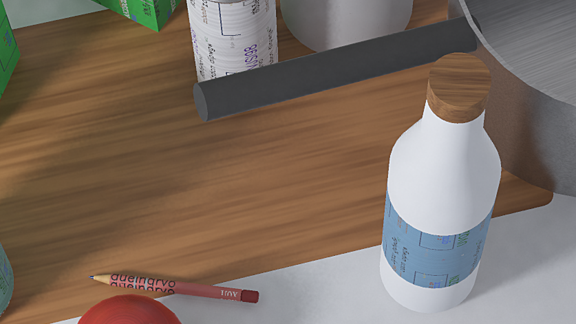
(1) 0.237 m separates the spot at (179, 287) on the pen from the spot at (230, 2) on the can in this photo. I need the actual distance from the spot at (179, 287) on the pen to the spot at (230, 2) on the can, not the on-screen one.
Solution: 0.237 m
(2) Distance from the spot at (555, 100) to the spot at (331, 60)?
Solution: ~0.171 m
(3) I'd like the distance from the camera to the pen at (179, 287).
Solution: ~1.198 m
